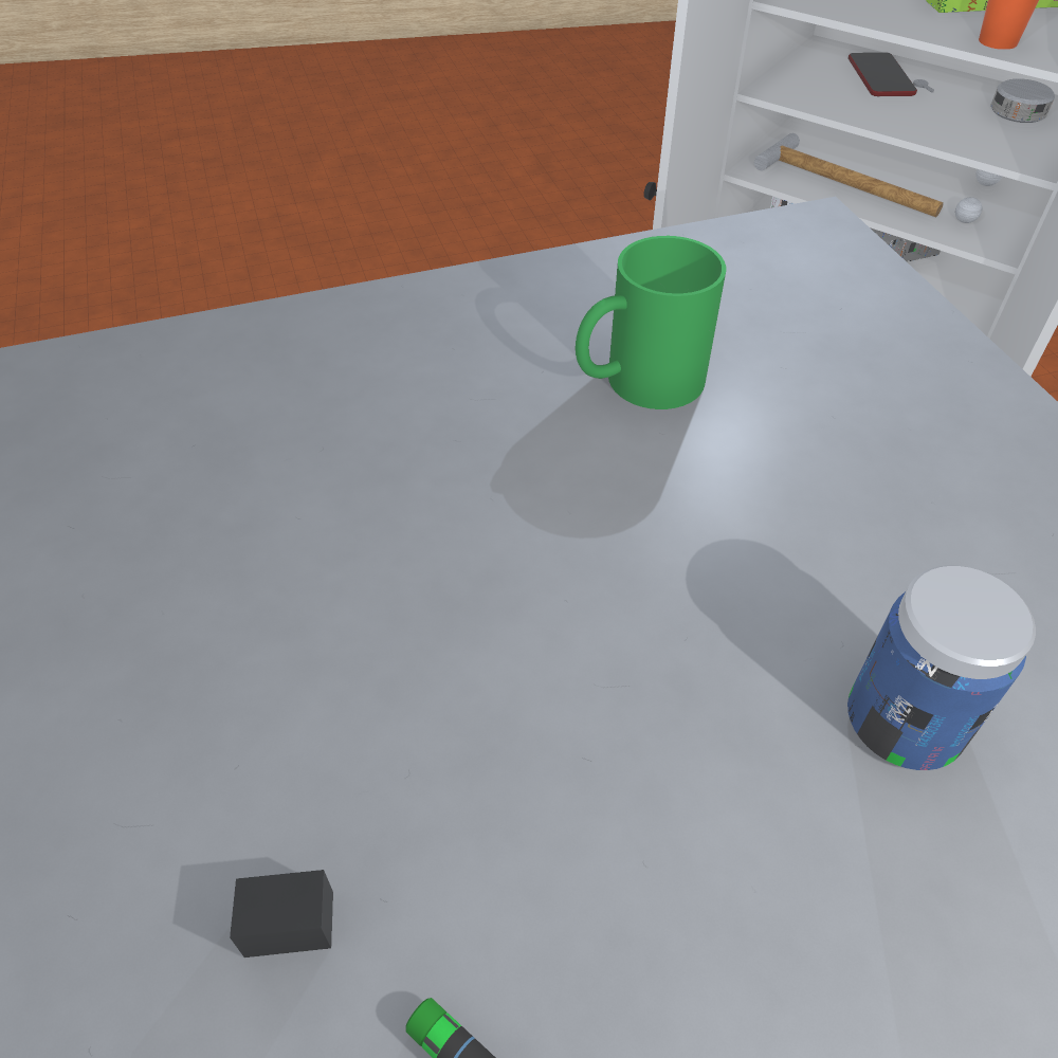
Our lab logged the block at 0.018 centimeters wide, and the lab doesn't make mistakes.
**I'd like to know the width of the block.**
That 0.018 centimeters doesn't fit this picture. I'd estimate 4.5 centimeters.

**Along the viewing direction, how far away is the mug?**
Around 64.3 centimeters.

